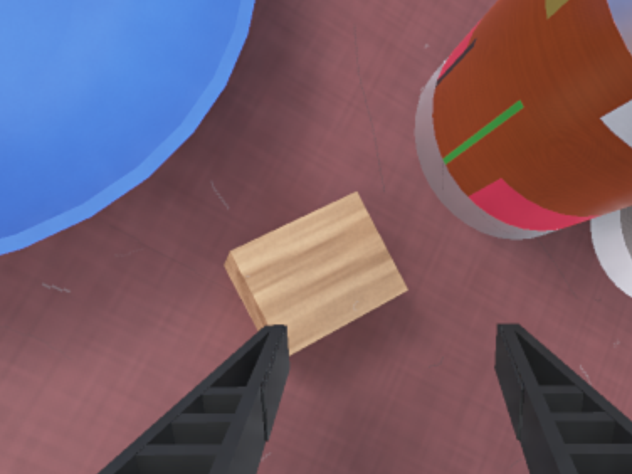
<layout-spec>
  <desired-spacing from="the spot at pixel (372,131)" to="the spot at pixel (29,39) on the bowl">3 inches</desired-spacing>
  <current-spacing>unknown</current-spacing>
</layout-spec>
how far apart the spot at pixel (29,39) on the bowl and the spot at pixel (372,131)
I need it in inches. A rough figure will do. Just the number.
4
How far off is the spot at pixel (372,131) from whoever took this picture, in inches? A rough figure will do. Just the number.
7
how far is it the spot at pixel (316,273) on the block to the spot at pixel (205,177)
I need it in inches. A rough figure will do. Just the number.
2
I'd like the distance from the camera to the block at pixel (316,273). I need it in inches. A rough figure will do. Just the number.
6
